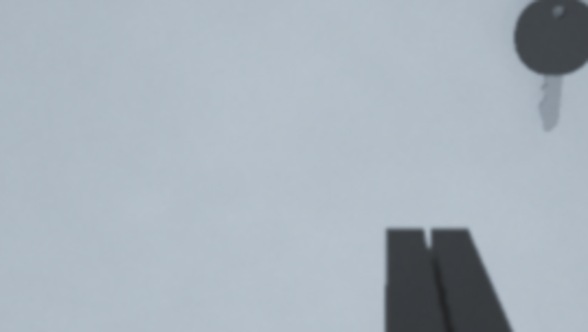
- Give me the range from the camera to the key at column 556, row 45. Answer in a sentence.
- The camera sees the key at column 556, row 45 at a depth of 20.7cm.
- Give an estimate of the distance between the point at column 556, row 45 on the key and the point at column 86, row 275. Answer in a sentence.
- The vector from the point at column 556, row 45 on the key to the point at column 86, row 275 has a length of 19cm.
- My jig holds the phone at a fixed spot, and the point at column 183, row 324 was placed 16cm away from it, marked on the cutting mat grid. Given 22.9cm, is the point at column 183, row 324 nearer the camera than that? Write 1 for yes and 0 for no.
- 1
